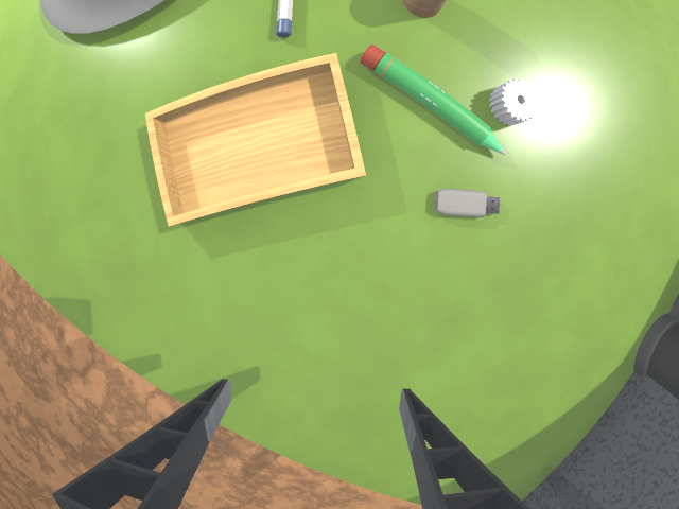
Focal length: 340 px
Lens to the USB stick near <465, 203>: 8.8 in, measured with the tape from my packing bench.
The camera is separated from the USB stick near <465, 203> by 8.8 in.
